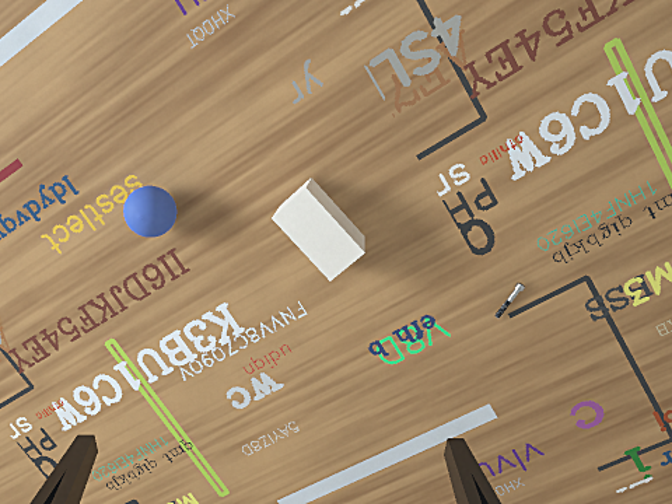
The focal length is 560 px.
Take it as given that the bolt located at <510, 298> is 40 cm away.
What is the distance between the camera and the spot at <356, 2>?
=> Approximately 35.3 cm
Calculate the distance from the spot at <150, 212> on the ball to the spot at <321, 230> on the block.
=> Approximately 11.4 cm
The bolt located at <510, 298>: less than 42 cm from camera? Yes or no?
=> Yes
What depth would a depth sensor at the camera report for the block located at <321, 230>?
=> Approximately 35.8 cm
